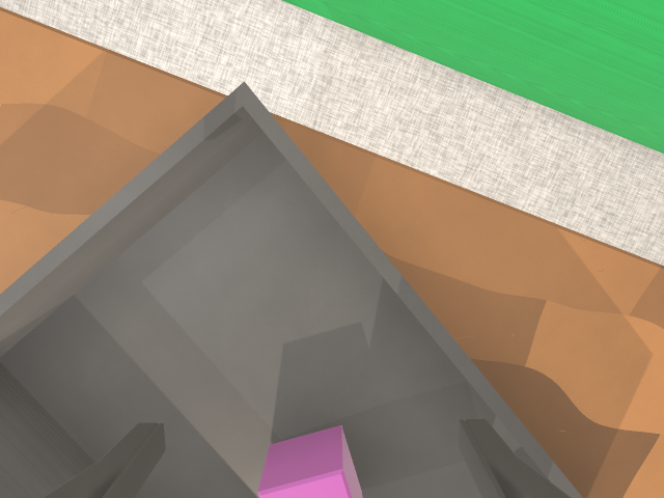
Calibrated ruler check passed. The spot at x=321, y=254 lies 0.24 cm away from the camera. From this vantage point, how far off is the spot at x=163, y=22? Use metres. It's about 1.007 meters away.
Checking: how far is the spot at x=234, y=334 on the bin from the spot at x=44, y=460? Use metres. 0.118 meters
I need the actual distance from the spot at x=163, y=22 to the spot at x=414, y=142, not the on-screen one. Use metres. approx 0.644 meters
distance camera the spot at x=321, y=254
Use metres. I think there's been a mix-up: it looks like 0.243 meters, not 0.24 cm.
